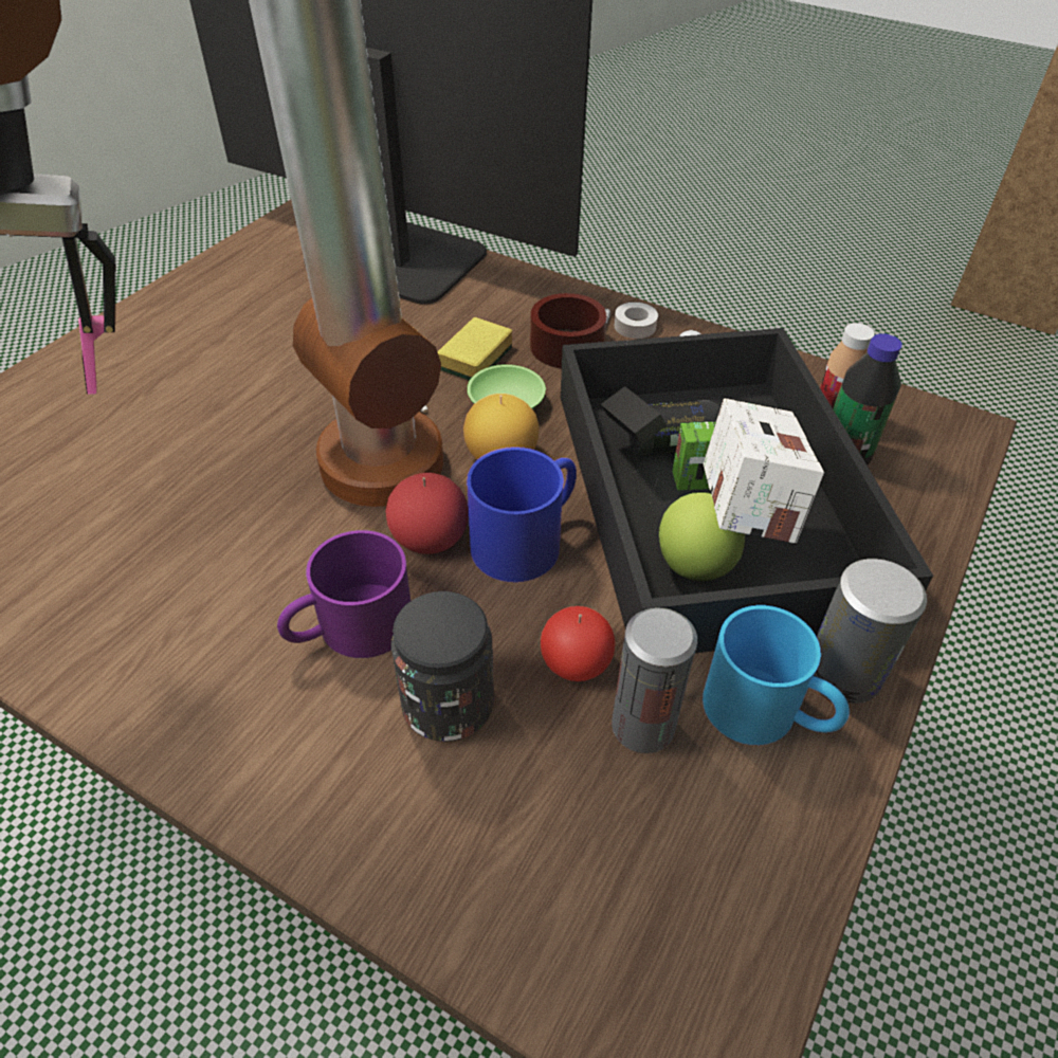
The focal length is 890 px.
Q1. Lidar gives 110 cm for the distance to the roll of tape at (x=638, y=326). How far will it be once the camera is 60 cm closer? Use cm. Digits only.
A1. 50

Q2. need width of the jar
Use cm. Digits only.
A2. 7.3

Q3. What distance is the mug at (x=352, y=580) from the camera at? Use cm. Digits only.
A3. 82.1

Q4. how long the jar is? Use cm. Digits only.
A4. 12.2

